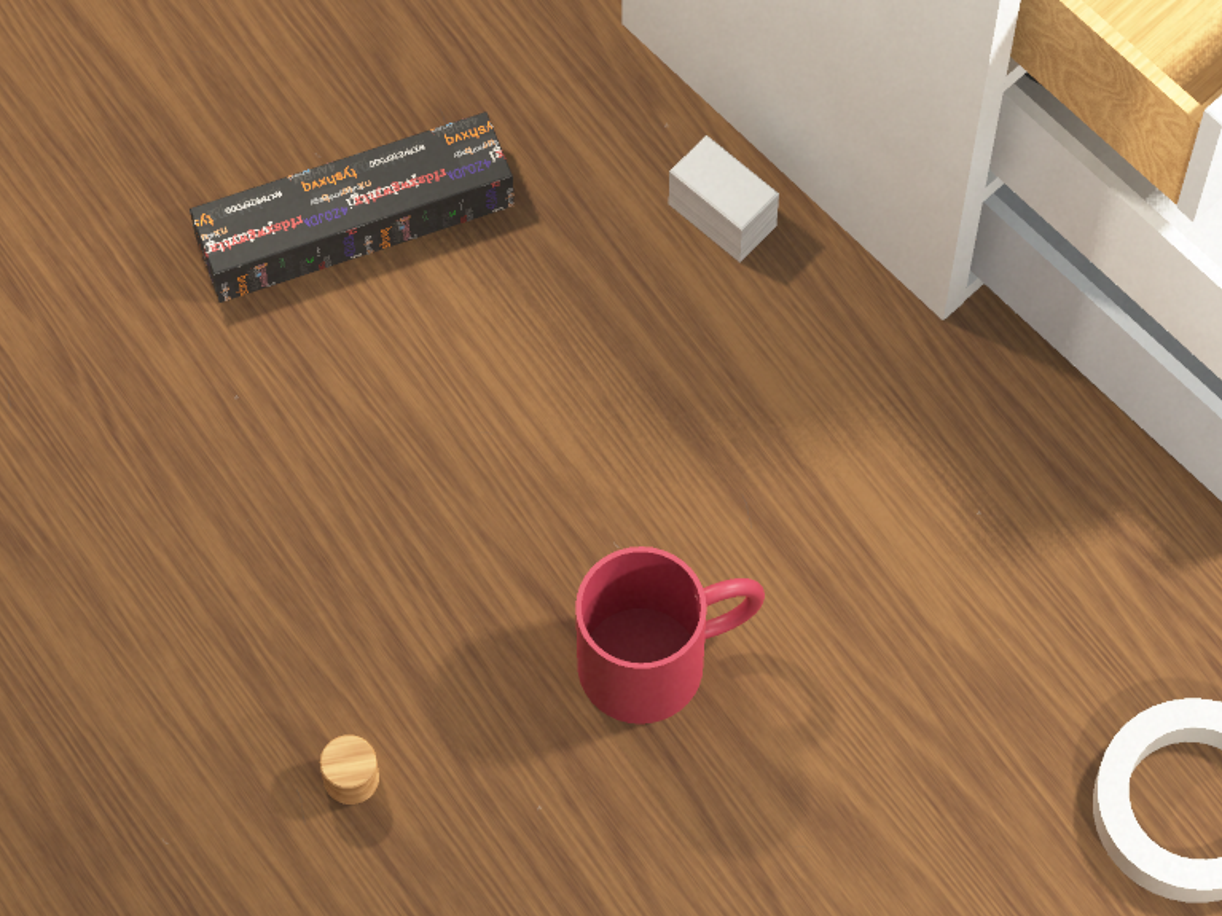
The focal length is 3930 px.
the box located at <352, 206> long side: 0.6 ft
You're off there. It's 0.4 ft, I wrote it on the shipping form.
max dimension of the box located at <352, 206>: 0.4 ft
